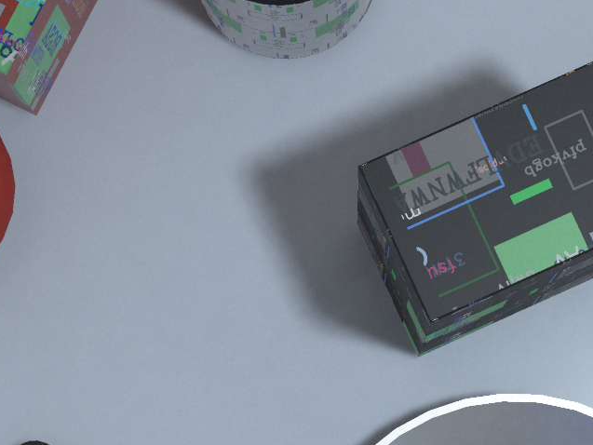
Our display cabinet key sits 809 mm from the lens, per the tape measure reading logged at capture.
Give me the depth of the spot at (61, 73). 1010 mm
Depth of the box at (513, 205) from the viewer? 842 mm
